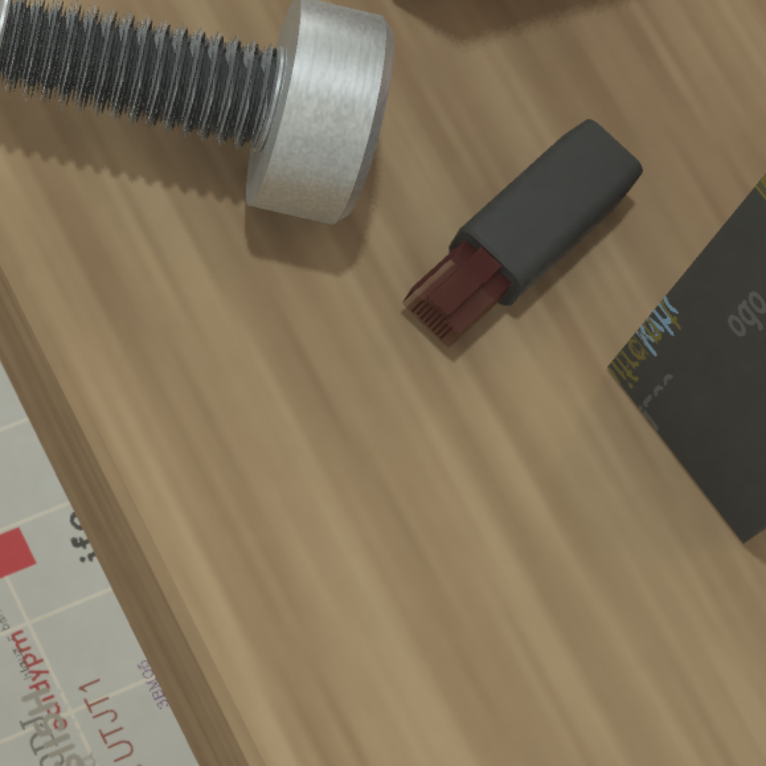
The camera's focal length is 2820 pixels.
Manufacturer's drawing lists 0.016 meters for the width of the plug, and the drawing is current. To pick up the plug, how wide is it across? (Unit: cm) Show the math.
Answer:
Actual span = 1.6 cm, as given
So the width is 1.6 cm.
